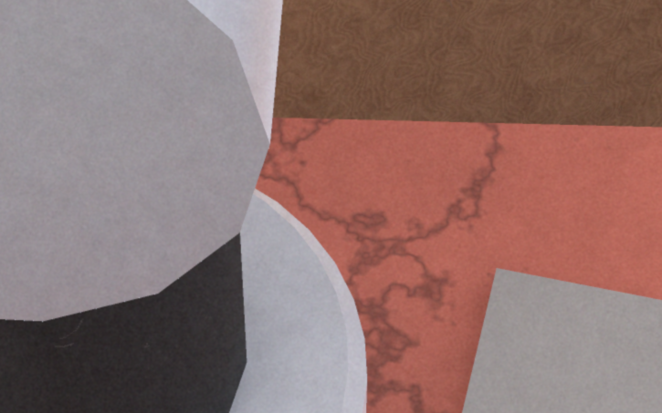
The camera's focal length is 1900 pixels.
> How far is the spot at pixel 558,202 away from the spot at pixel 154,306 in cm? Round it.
Close to 16 centimeters.
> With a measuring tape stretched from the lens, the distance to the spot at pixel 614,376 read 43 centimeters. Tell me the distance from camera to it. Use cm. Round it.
It's 43 centimeters.
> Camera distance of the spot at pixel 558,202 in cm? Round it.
Depth: 47 centimeters.
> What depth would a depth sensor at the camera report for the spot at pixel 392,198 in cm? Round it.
It's 47 centimeters away.
